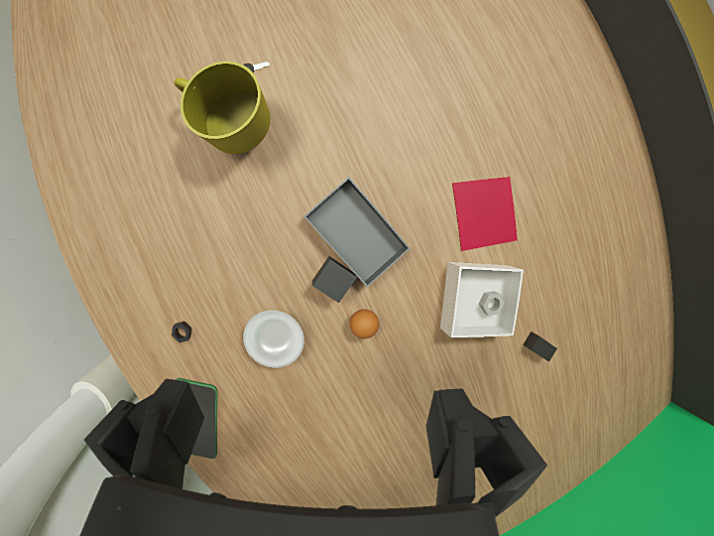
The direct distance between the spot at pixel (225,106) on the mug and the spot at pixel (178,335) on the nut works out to 0.32 meters.
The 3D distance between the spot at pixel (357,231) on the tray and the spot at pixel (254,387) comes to 0.27 meters.
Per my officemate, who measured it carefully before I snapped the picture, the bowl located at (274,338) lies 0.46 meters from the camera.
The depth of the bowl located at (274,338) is 0.46 meters.
